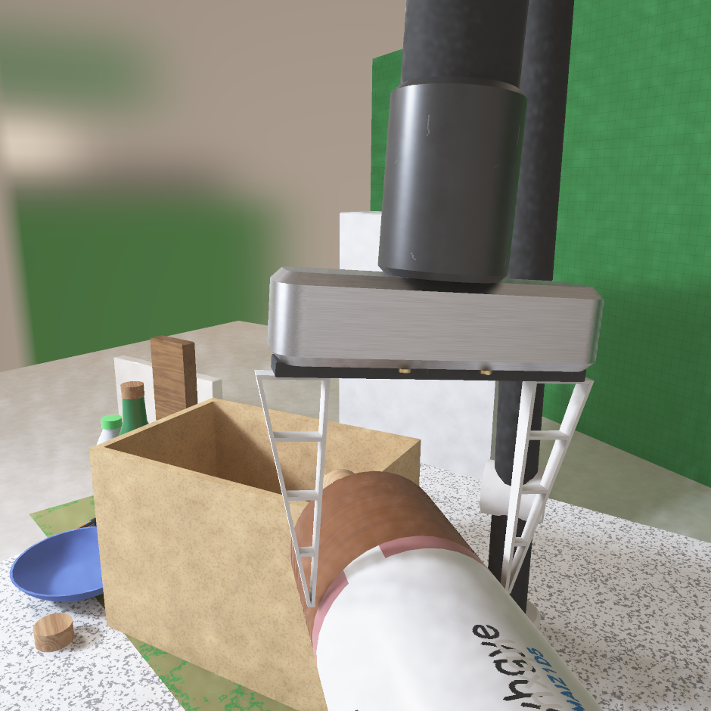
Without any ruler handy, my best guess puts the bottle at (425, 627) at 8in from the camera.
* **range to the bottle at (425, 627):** 9in
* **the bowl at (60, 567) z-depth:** 34in
